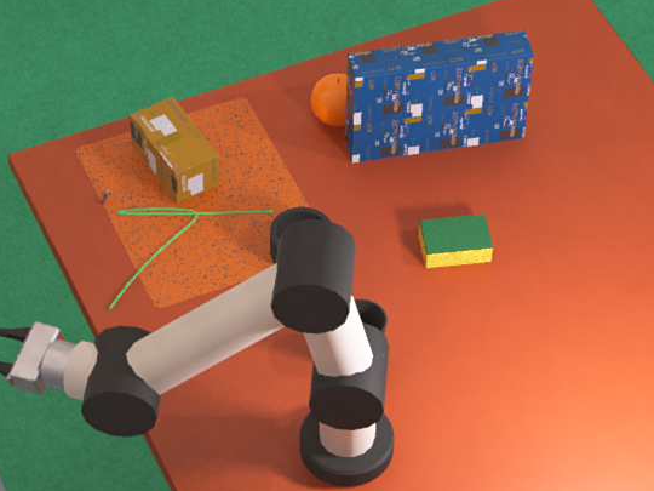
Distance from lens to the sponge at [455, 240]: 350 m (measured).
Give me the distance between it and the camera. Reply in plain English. It looks closer to 352 centimeters, so I'd double-check that 350 m.
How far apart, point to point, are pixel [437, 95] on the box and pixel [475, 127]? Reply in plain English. The distance is about 11 centimeters.
